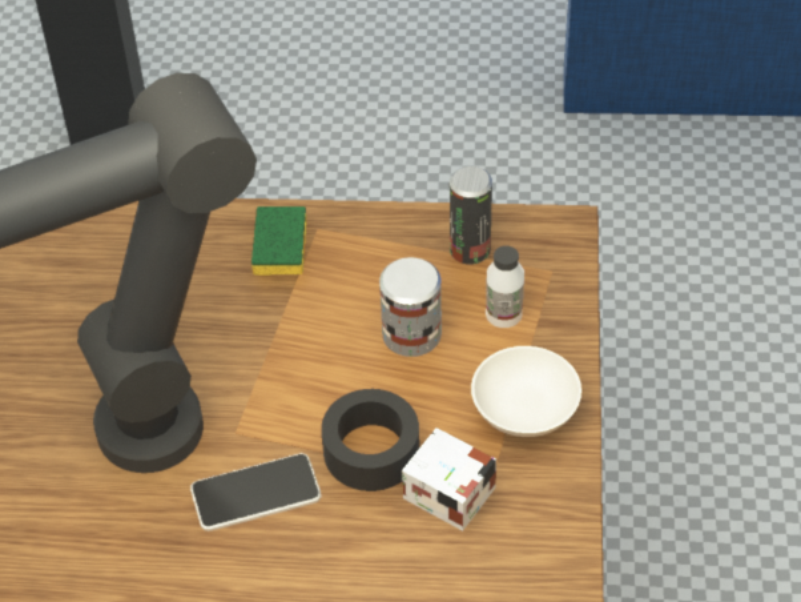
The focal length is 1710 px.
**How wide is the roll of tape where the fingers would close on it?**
0.11 m wide.

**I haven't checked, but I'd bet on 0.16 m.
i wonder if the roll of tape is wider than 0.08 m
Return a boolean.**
True

